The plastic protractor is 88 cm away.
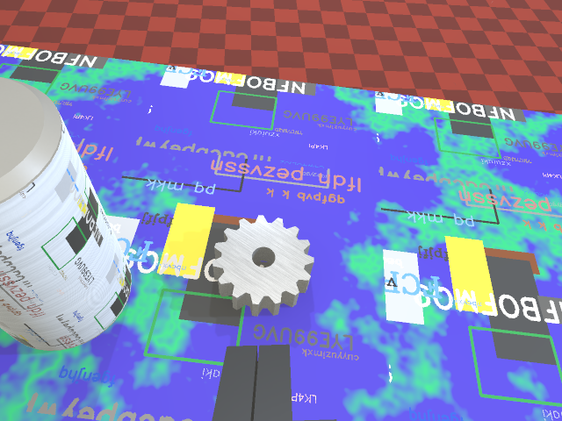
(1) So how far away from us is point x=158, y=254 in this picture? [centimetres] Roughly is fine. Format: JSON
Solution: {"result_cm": 25}
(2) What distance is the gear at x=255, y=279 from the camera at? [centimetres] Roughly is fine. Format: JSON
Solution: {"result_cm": 23}
